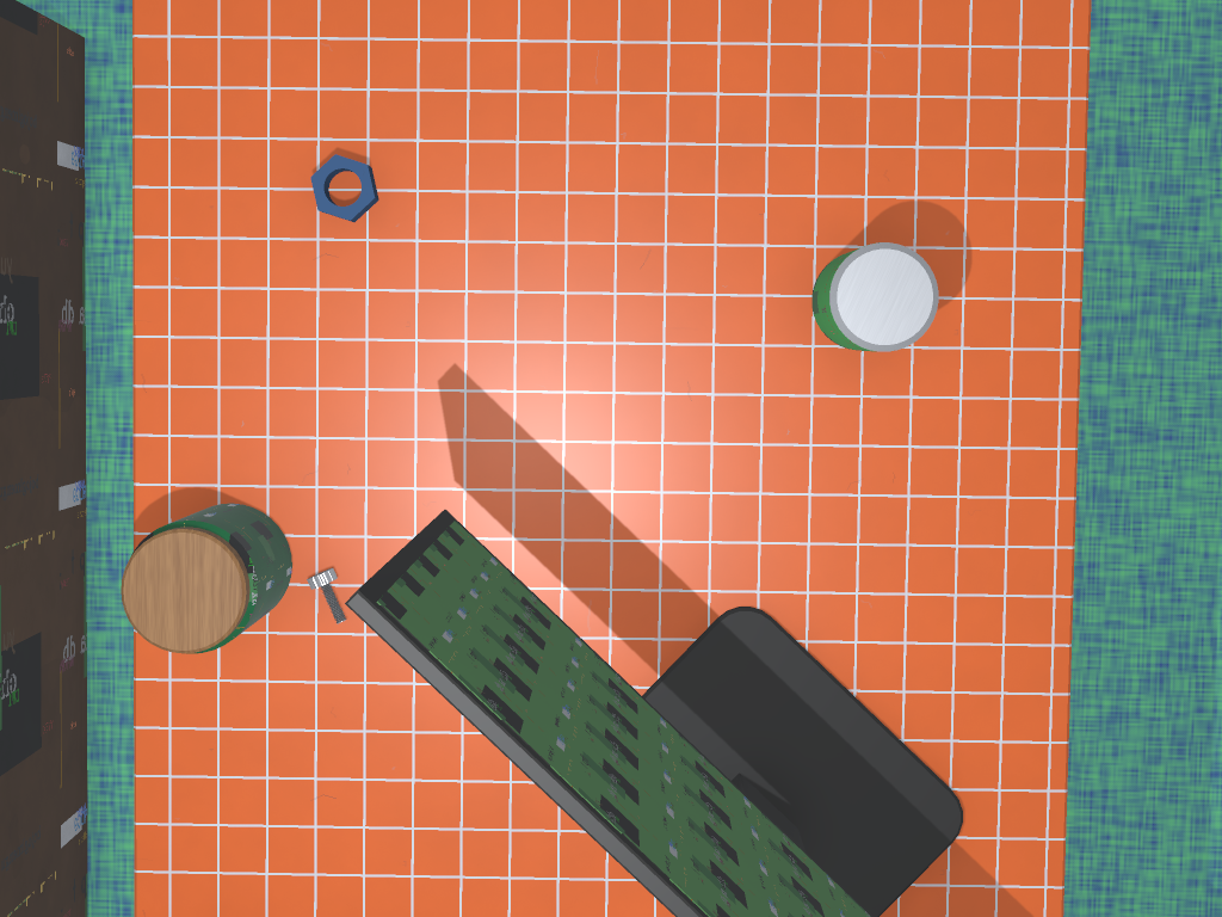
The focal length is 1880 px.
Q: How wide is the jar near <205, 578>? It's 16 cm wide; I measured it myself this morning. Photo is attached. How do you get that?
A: Real size = 16.0 cm (from the question)
So the width is 16.0 cm.
